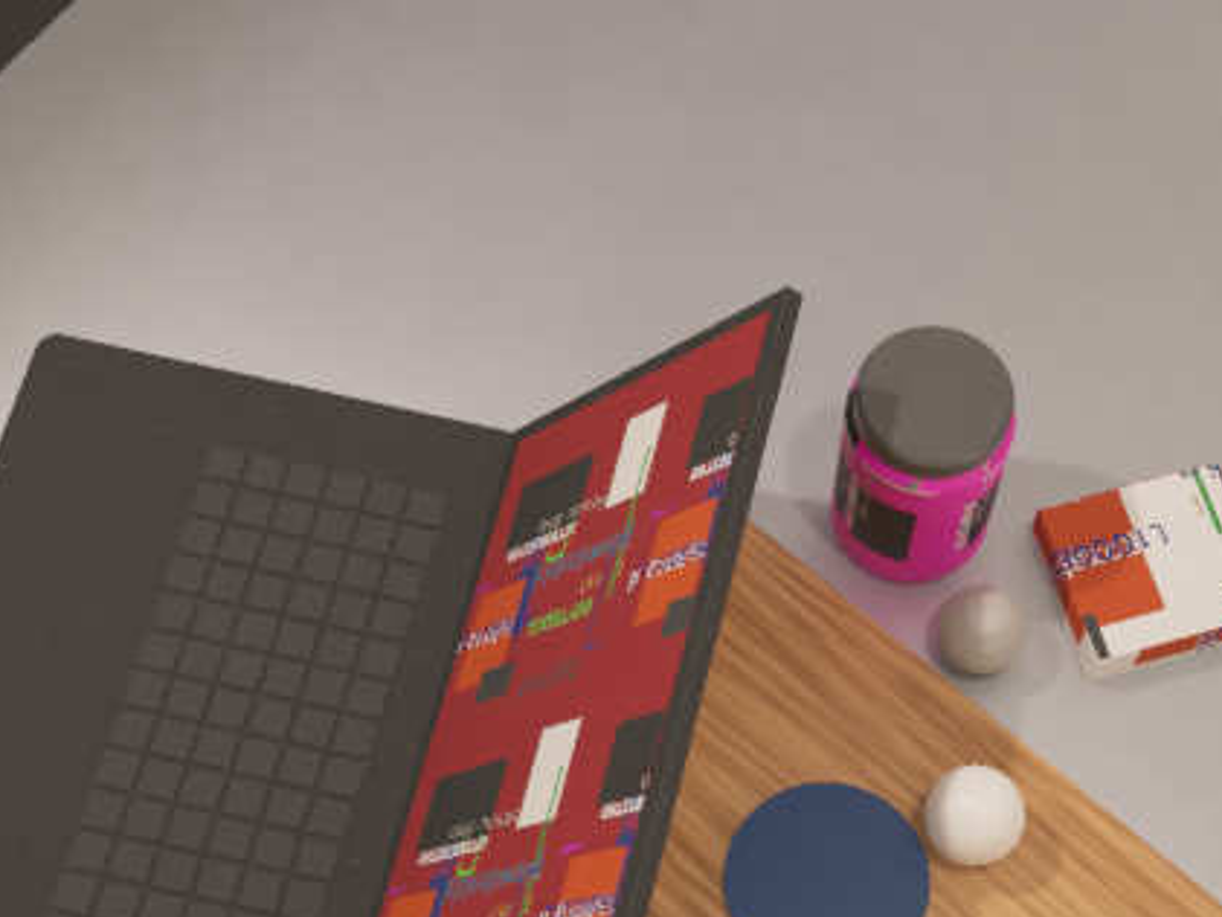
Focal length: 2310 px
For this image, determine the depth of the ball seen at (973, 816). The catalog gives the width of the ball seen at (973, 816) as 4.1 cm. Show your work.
True size = 4.1 cm, as given
Endpoints: (924, 815), (1023, 815)
Size in the image = 1023 − 924 = 99 px
Depth = focal length × true size ÷ size in the image = 2310 × 4.1 ÷ 99 = 95.7 cm
